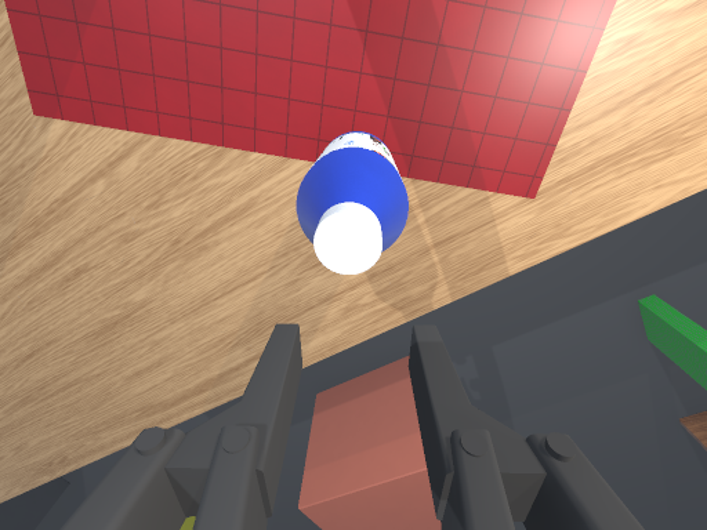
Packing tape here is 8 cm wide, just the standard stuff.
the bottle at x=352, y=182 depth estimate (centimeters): 16
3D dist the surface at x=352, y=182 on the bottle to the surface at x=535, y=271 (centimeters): 138
